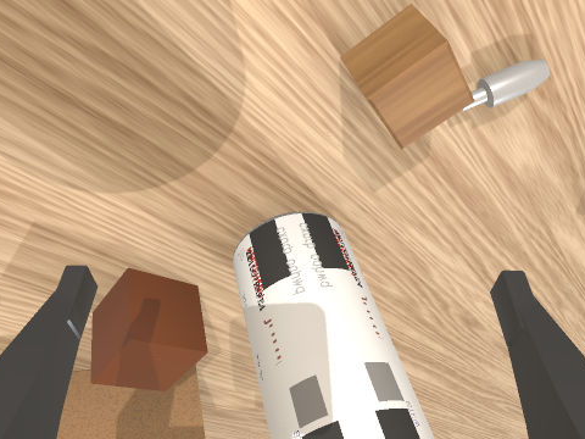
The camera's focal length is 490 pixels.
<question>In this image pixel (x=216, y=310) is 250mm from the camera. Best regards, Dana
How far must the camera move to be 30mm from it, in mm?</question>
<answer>220mm.</answer>
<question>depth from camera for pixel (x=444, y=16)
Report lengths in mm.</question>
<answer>Around 161mm.</answer>
